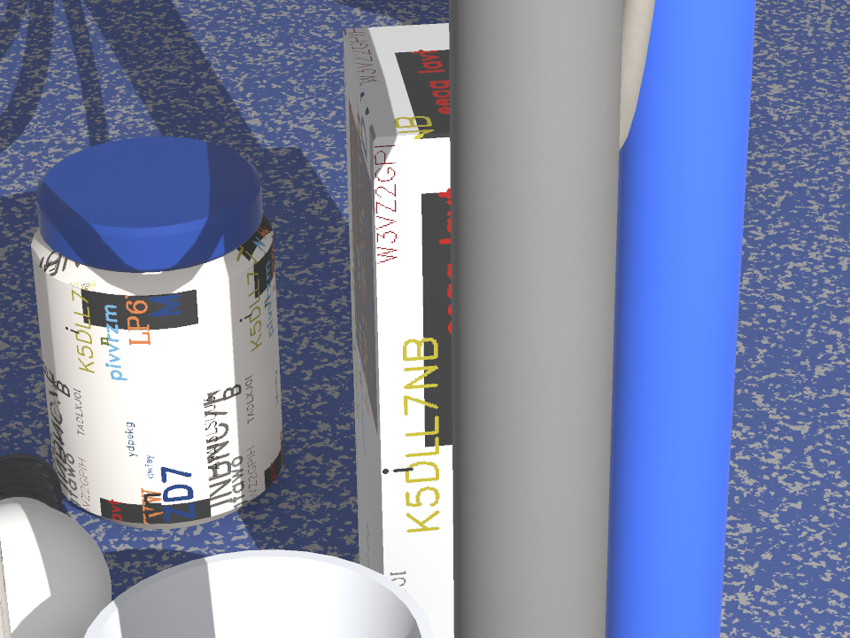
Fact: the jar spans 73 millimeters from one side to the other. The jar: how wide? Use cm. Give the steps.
Physical size = 7.3 cm (from the question)
Answer: 7.3 cm
